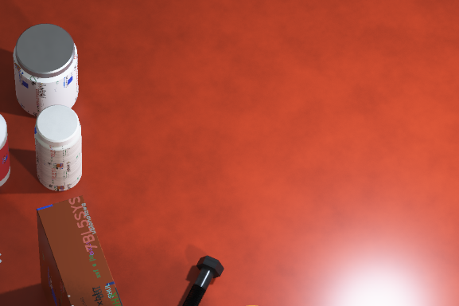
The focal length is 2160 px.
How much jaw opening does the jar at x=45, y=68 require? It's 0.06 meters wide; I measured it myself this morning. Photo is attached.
0.06 meters
